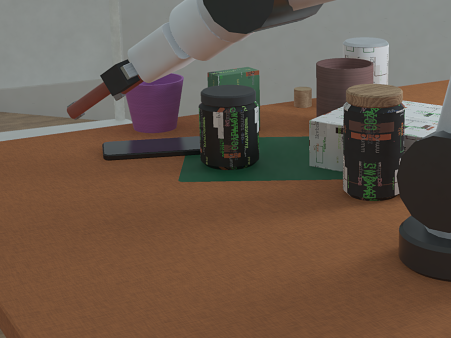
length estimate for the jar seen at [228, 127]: 0.1 m
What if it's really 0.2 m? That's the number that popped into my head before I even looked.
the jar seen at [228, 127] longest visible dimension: 0.1 m
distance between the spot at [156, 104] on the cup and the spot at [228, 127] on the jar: 0.2 m
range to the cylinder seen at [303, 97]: 1.6 m
